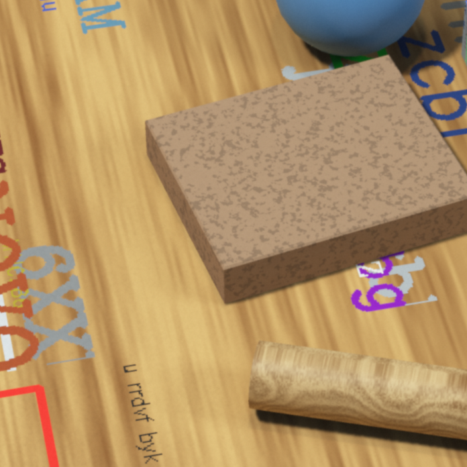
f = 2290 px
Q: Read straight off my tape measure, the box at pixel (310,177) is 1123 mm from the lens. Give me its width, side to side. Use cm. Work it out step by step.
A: Distance: about 112.3 cm (given)
Opposite edges: (178, 214), (441, 135)
Span in pixels = sqrt((441 - 178)^2 + (214 - 135)^2) = 275 px
Actual span = distance * span in pixels / focal length = 112.3 * 275 / 2290 = 13.5 cm
